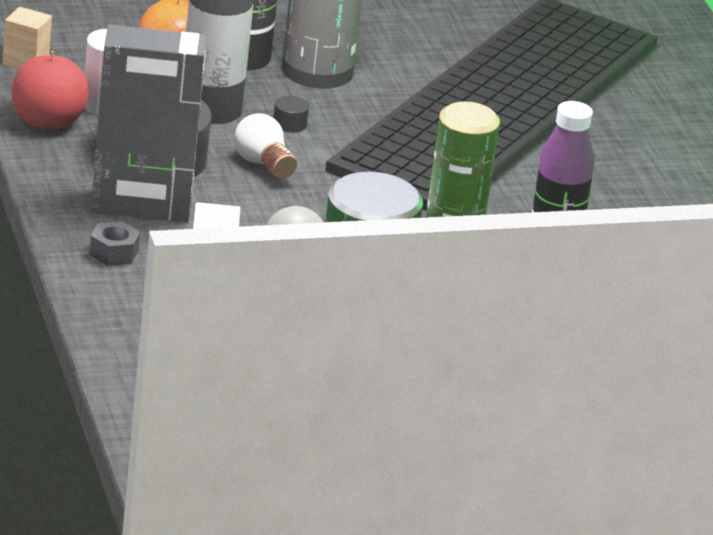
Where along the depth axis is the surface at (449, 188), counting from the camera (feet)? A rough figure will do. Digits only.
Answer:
11
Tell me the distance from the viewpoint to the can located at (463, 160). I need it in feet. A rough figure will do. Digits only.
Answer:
11
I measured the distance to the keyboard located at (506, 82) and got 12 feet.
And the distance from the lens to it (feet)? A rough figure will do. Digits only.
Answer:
12
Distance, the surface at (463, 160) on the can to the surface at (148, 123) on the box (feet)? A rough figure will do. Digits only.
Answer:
1
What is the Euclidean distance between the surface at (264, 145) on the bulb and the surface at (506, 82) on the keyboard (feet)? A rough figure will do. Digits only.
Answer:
1
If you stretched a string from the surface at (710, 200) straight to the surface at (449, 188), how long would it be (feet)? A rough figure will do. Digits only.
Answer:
1
